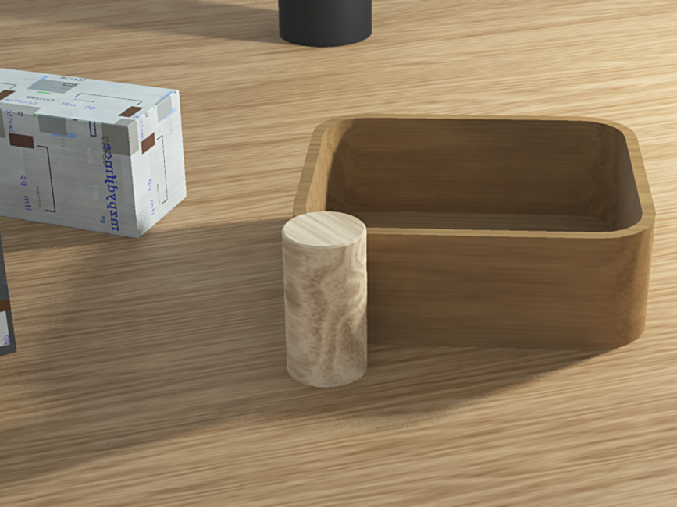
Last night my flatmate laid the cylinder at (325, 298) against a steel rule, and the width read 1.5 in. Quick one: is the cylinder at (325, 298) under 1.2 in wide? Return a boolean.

false

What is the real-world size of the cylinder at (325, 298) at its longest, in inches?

3.3 in

